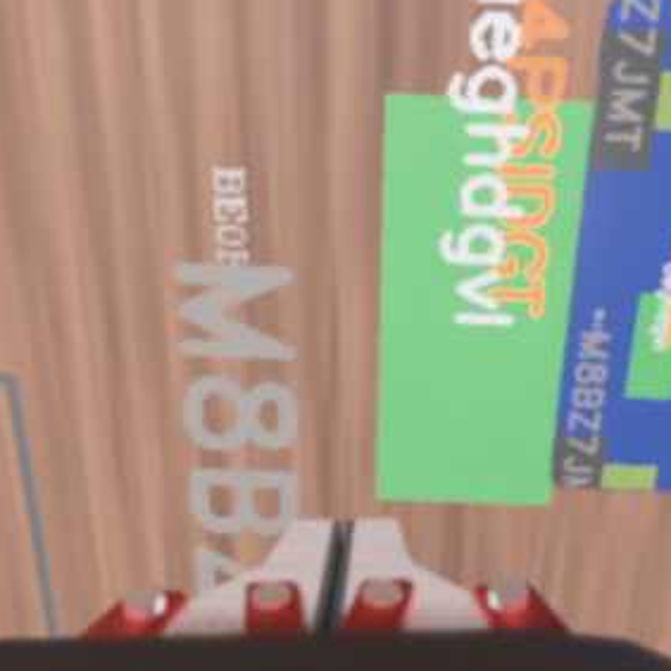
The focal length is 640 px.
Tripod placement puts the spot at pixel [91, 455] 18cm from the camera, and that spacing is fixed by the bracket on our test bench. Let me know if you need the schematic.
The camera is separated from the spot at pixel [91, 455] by 18cm.
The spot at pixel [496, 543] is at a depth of 17cm.
